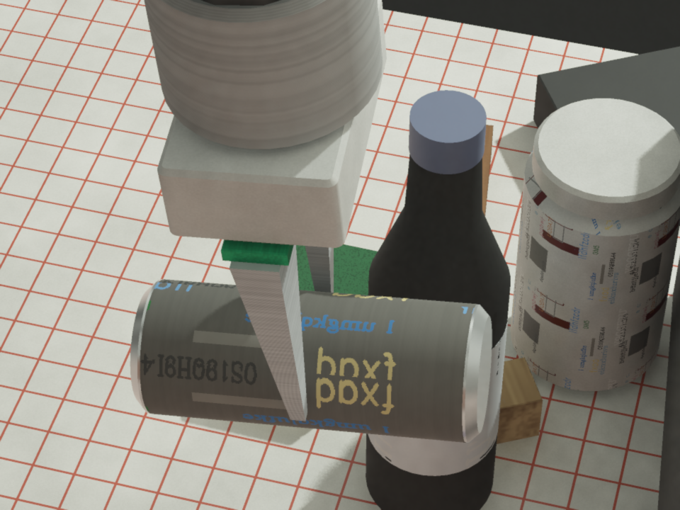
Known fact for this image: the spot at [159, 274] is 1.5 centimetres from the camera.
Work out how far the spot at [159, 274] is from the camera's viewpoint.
About 106.5 centimetres, going by the photo. Is 1.5 centimetres a typo?
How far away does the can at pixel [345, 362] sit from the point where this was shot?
~77.8 centimetres
